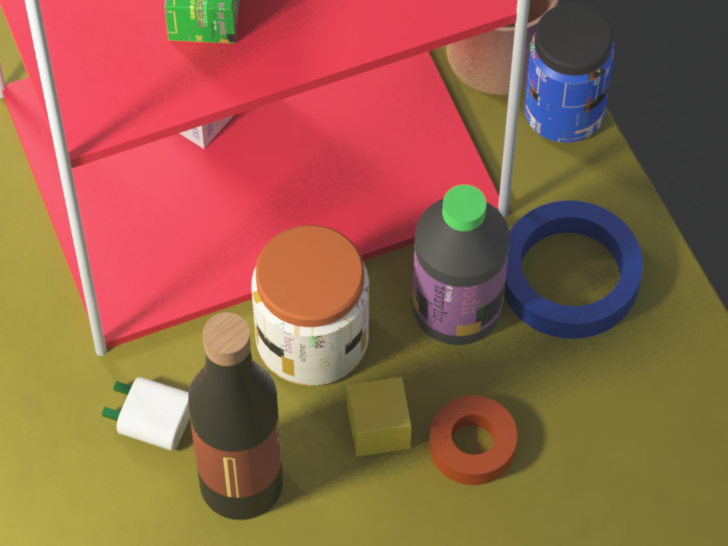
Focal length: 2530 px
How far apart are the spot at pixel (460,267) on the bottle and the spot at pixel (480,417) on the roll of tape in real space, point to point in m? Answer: The distance is about 0.12 m.
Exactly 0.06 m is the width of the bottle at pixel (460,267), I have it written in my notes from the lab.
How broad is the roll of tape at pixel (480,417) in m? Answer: 0.06 m
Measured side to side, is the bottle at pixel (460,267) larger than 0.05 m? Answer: Yep
